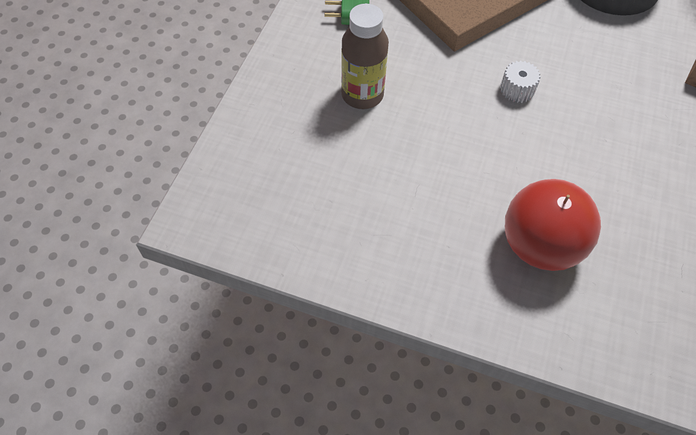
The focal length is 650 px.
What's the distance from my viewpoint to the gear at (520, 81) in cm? 65.3 centimetres
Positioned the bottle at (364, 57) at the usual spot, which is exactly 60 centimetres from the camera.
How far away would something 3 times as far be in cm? 180 centimetres
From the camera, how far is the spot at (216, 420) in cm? 124 centimetres
